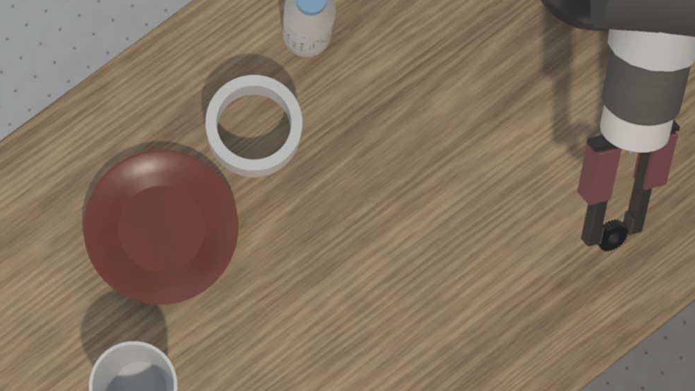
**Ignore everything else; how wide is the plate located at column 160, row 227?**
The width of the plate located at column 160, row 227 is 0.16 m.

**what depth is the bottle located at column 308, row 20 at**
The camera is separated from the bottle located at column 308, row 20 by 1.63 m.

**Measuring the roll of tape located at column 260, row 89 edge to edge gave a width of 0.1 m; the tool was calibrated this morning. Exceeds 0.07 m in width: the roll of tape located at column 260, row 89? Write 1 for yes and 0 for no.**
1

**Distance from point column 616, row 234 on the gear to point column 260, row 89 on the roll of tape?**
Measured in 3D, the distance from point column 260, row 89 on the roll of tape to point column 616, row 234 on the gear is 0.41 m.

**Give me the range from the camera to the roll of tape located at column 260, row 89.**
The z-distance from the camera to the roll of tape located at column 260, row 89 is 1.77 m.

